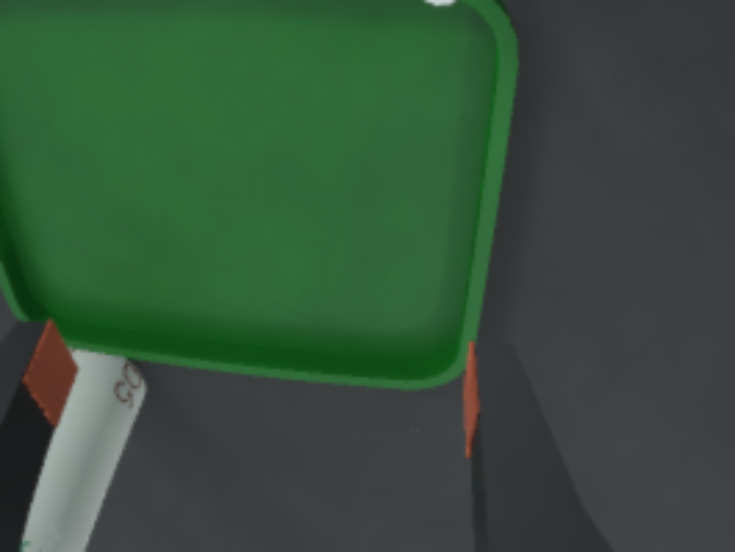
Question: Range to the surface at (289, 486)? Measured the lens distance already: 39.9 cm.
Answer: 39.9 cm.

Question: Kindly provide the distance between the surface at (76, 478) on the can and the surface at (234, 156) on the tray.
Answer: ~16 cm.

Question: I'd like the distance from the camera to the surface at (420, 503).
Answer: ~39.8 cm.

